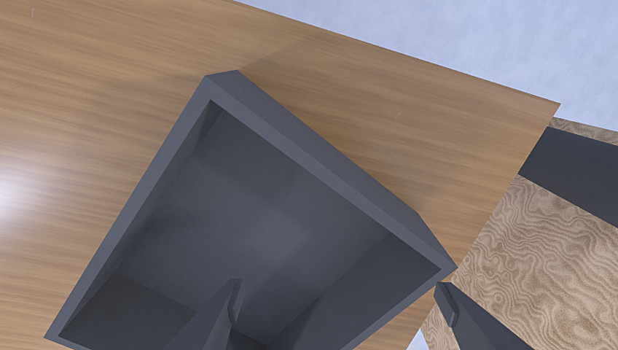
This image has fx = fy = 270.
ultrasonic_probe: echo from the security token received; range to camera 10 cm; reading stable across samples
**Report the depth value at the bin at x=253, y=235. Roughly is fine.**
Roughly 20 cm from the viewpoint.

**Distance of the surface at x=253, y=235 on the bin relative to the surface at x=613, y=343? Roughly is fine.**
It comes to 53 cm.

